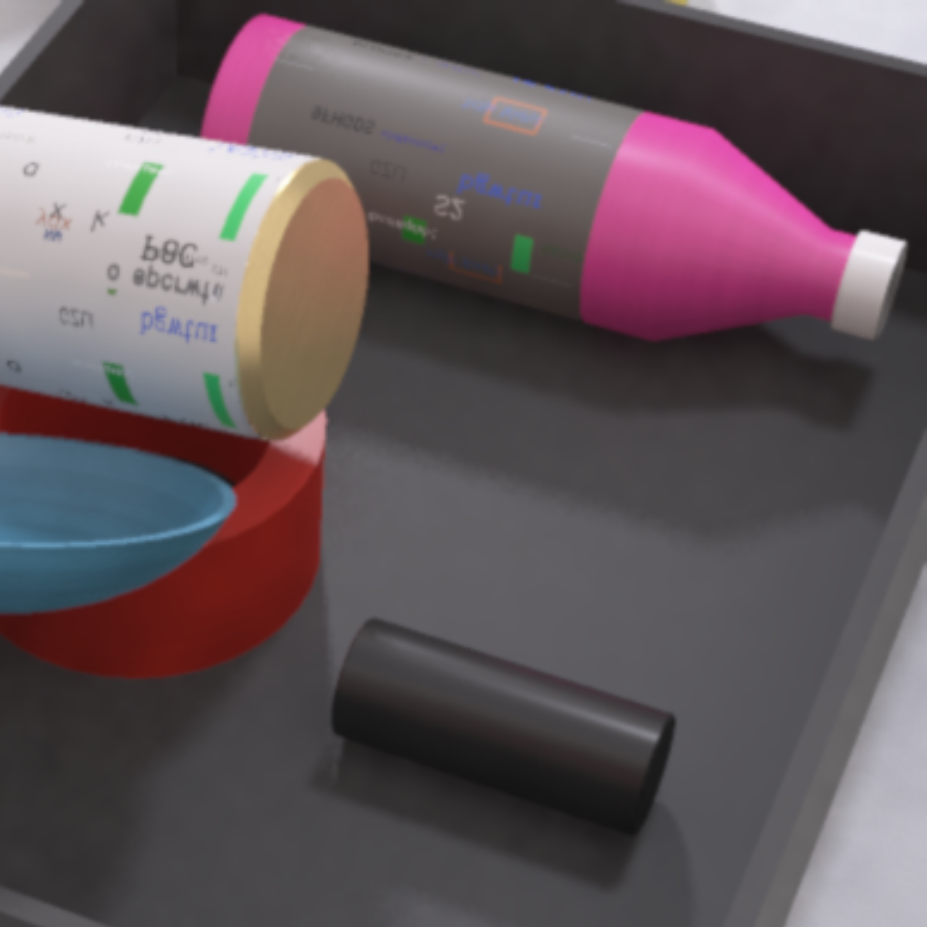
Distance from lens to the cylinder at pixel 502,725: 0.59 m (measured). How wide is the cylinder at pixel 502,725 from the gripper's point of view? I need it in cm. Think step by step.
Distance ≈ 59.0 cm (as stated)
Edges: (481, 785), (521, 665)
Size in the image = √((521 − 481)² + (785 − 665)²) = 126 px
Focal length ≈ 2780 px
Physical size = distance × size in the image / focal length = 59.0 × 126 / 2780 = 2.7 cm
